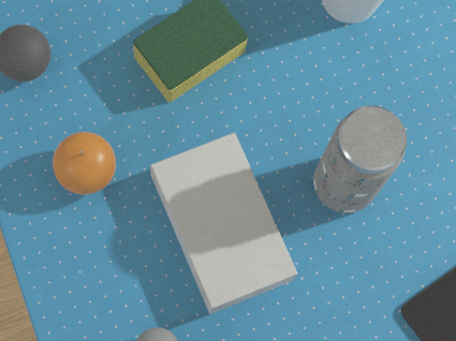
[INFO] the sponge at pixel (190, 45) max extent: 0.105 metres
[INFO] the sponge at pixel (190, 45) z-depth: 1.086 metres
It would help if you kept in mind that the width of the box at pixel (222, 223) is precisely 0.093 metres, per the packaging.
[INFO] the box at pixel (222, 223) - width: 0.093 metres
